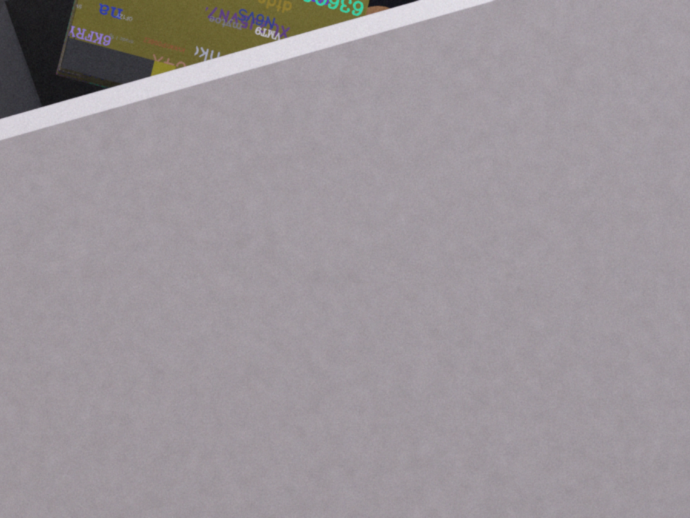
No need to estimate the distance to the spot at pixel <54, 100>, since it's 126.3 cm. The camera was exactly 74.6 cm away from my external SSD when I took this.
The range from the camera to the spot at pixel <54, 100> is 126.3 cm.
